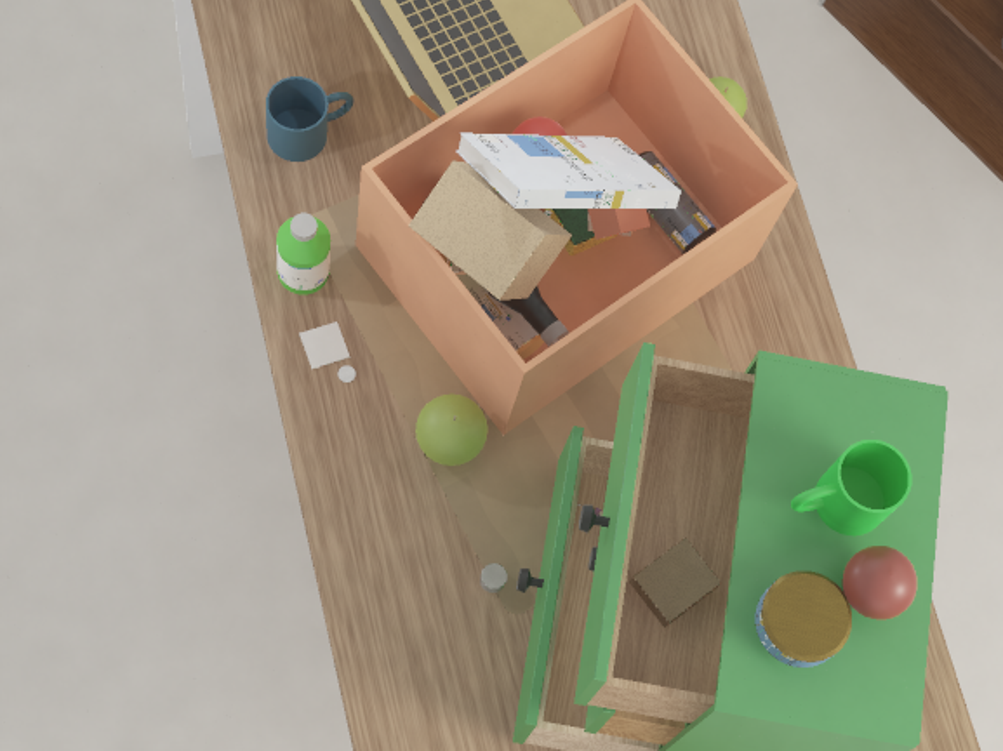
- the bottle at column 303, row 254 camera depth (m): 2.16
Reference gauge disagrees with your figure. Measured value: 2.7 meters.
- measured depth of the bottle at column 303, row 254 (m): 2.7
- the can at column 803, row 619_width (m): 0.11
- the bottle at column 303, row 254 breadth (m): 0.08
